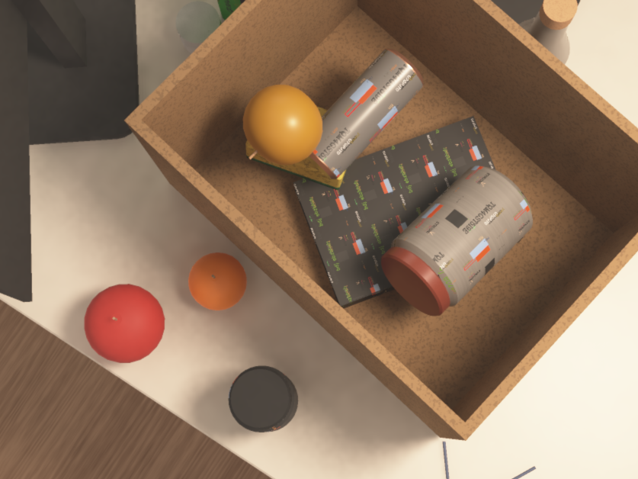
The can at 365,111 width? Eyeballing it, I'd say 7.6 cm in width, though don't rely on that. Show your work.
Depth ≈ 94.2 cm
Edges: (342, 95), (381, 131)
Apparent span = √((381 − 342)² + (131 − 95)²) = 53 px
Focal length ≈ 960 px
True span = depth × apparent span / focal length = 94.2 × 53 / 960 = 5.2 cm
